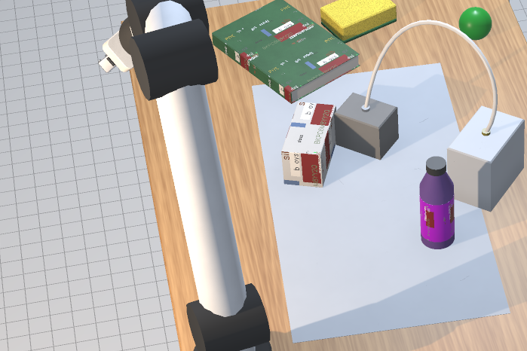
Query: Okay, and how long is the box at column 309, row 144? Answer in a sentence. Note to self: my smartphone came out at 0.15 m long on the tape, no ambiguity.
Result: The span of the box at column 309, row 144 along its longest direction is 0.14 m.
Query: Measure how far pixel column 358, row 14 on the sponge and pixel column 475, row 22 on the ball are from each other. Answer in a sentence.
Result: The segment joining pixel column 358, row 14 on the sponge and pixel column 475, row 22 on the ball has a length of 0.2 m.
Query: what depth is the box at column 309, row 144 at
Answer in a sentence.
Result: In camera coordinates, the box at column 309, row 144 has a depth of 3.08 m.
